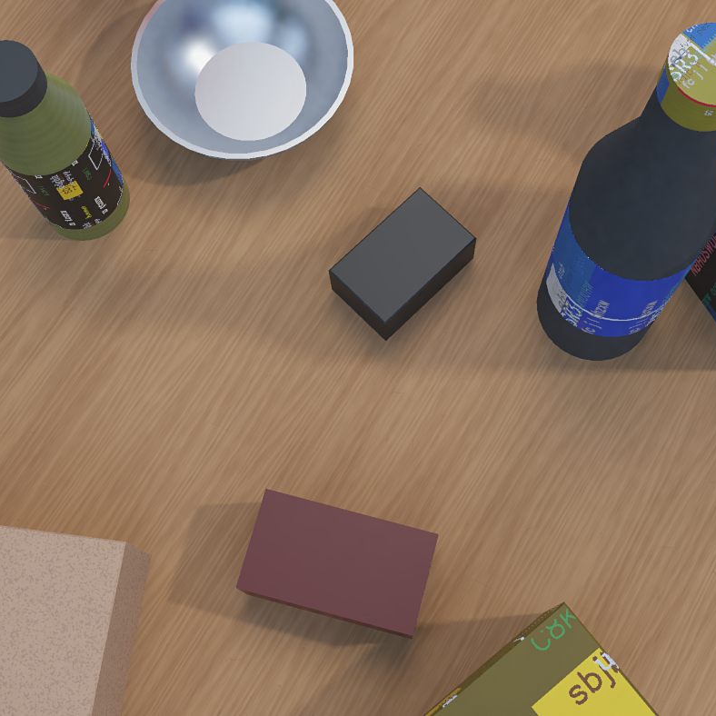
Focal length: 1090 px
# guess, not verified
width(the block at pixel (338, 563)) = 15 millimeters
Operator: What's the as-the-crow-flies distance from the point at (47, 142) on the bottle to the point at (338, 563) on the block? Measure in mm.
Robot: Approx. 230 millimeters
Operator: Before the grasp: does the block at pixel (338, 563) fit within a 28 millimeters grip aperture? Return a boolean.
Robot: False
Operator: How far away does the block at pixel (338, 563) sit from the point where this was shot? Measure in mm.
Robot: Approx. 495 millimeters
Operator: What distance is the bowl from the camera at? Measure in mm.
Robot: Approx. 605 millimeters
